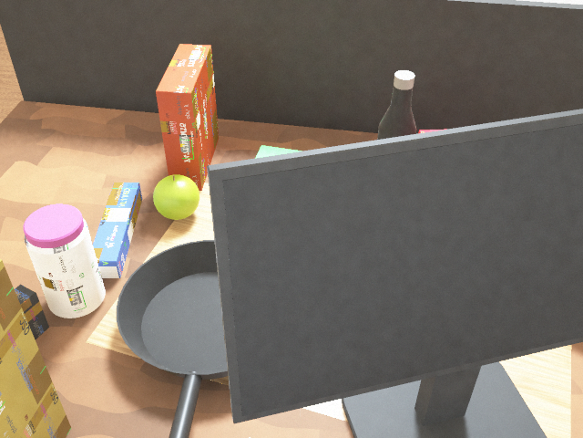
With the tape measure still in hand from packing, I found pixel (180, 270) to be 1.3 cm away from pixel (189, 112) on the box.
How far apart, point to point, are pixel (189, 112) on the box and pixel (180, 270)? That 1.3 cm doesn't fit this picture. I'd estimate 25.2 cm.
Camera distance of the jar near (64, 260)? Around 81.7 cm
